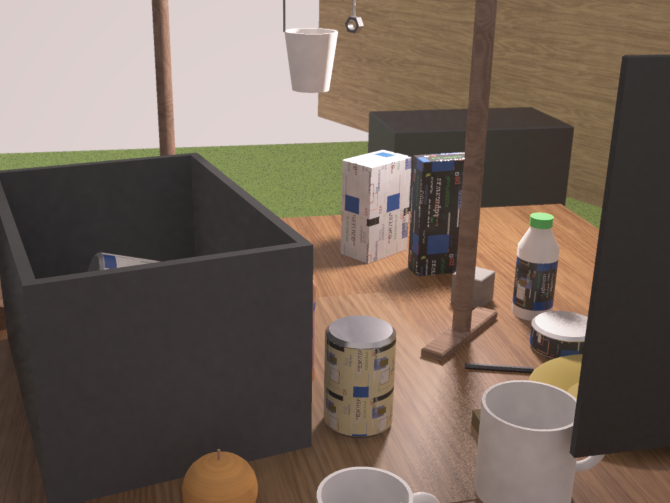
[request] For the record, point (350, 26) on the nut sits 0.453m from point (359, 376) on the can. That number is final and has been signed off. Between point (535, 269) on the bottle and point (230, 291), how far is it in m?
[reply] 0.507m
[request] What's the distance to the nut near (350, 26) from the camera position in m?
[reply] Depth: 1.061m.
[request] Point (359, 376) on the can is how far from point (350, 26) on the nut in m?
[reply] Based on your figure, 0.453m.
